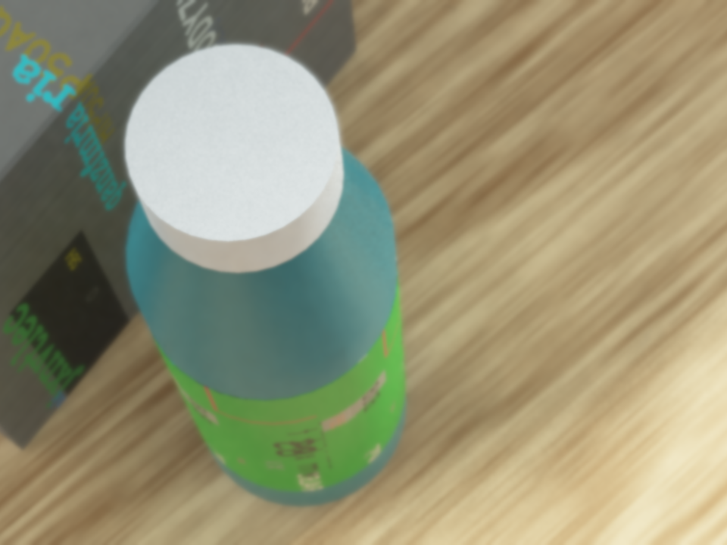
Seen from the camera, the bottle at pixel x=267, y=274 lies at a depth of 267 millimetres.
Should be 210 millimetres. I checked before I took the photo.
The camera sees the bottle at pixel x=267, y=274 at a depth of 210 millimetres.
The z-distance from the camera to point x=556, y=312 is 308 millimetres.
